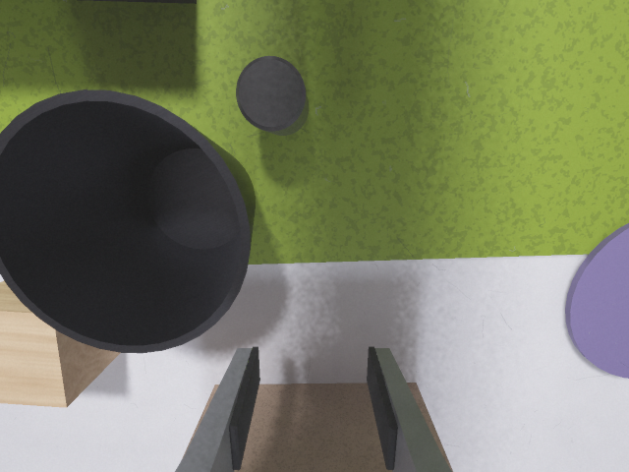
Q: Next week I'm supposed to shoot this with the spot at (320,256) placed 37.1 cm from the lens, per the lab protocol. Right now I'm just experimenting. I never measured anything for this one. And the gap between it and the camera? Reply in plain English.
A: In camera coordinates, the spot at (320,256) has a depth of 18.5 cm.
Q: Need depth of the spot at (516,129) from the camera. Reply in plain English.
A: The spot at (516,129) sits 16.7 cm from the camera.
